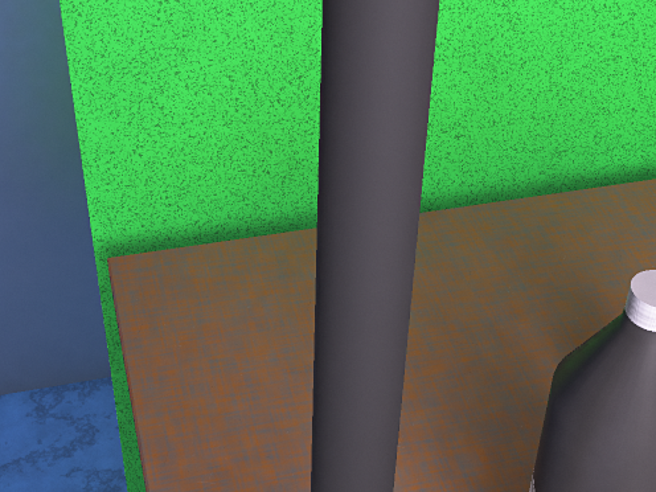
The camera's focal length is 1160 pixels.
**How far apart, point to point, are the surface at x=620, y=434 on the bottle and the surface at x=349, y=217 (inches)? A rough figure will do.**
9in

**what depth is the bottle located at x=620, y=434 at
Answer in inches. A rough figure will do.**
24in

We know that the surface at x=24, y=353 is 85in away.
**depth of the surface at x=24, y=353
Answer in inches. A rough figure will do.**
85in

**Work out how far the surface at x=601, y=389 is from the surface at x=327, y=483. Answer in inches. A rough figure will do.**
6in

